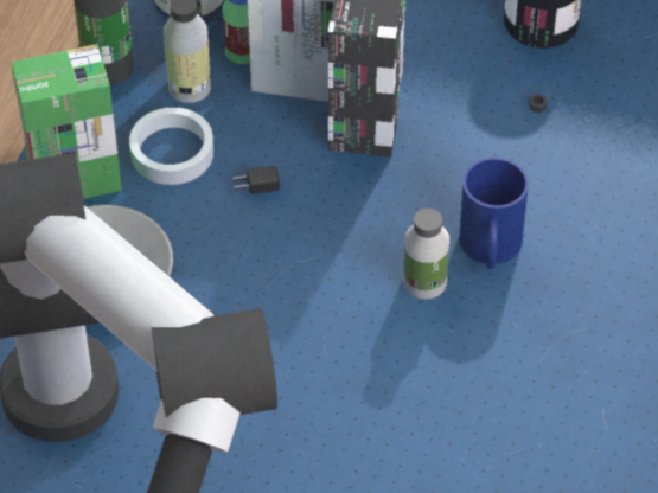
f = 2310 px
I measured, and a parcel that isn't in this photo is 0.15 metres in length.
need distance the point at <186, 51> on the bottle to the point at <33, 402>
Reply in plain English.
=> Straight-line distance, the point at <186, 51> on the bottle to the point at <33, 402>: 0.47 metres.
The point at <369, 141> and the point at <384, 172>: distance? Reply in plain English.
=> Taking depth into account, the point at <369, 141> and the point at <384, 172> are 0.04 metres apart.
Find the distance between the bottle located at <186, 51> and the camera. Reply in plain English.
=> The z-distance from the camera to the bottle located at <186, 51> is 2.6 metres.
